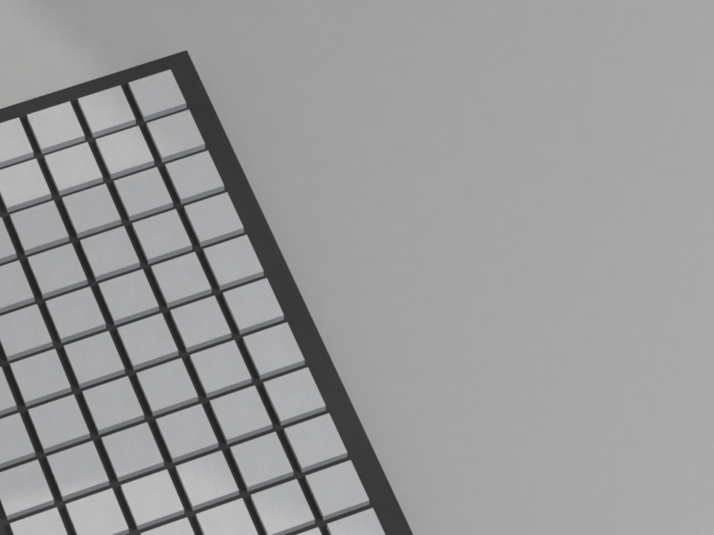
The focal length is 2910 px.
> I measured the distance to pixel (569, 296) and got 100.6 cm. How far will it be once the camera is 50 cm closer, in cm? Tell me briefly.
Going by the figure you gave, it's 50.6 cm.
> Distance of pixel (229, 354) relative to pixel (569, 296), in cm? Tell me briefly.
It comes to 12.3 cm.
